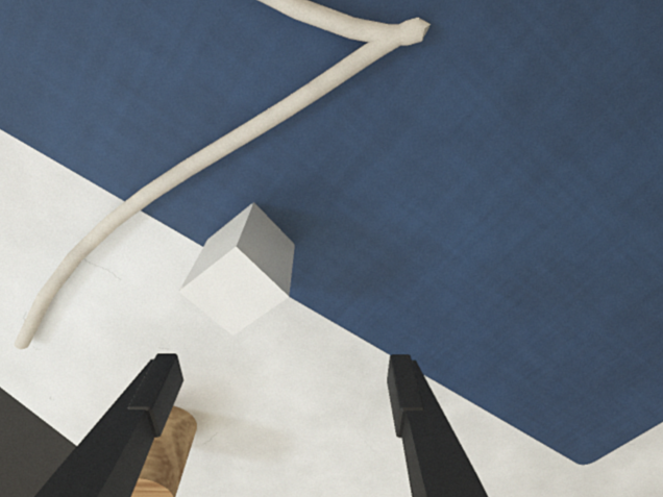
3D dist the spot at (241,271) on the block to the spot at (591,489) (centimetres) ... 34.1
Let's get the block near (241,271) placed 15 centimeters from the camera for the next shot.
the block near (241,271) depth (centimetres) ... 13.9
